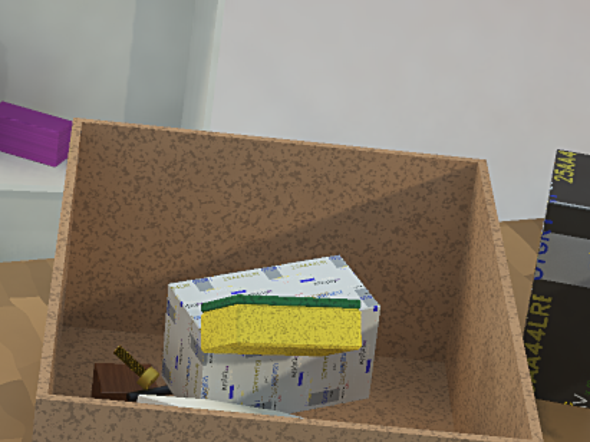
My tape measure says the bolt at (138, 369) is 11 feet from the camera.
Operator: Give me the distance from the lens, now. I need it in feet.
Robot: 11 feet
